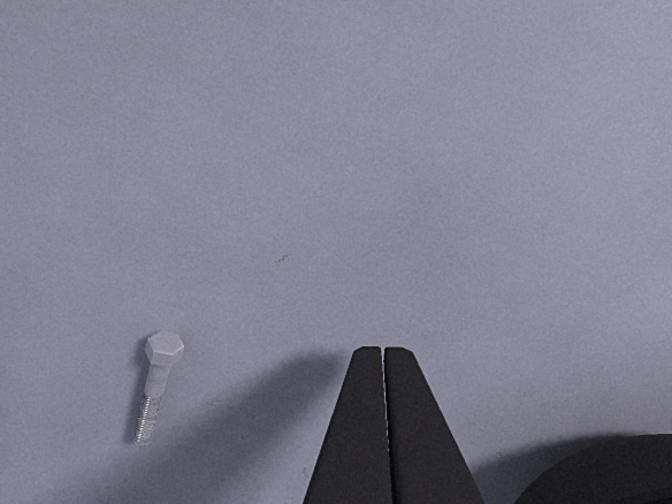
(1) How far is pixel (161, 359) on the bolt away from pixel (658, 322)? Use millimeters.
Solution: 98 mm.
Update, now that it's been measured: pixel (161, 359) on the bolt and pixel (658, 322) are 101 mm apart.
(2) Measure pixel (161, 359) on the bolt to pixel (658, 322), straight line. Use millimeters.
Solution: 101 mm.
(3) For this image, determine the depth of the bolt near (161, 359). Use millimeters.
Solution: 135 mm.
